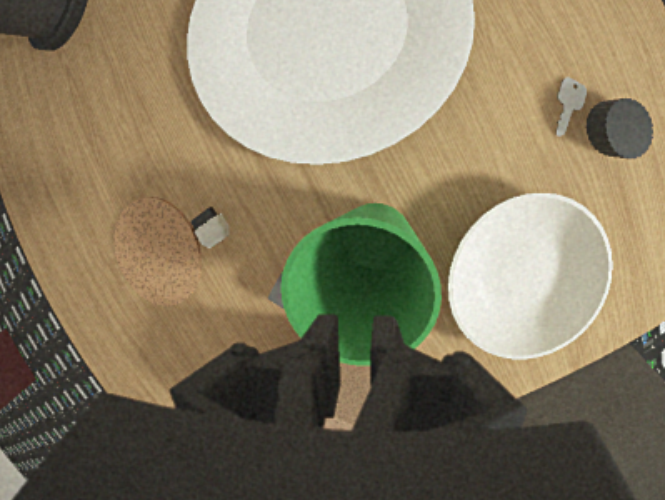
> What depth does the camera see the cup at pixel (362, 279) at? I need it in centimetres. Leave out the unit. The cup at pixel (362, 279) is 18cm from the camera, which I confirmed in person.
18
